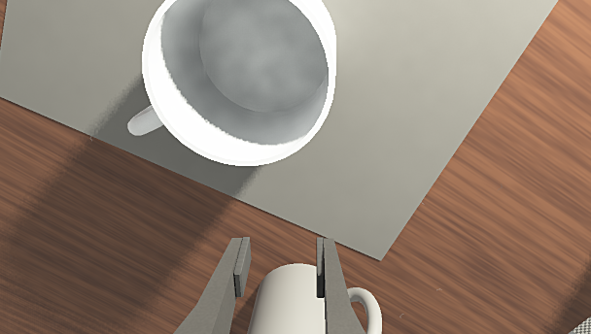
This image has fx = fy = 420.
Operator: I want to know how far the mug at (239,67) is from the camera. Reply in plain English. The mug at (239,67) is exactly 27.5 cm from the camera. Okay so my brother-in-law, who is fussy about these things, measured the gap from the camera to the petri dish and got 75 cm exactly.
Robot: The depth is 27.5 cm.
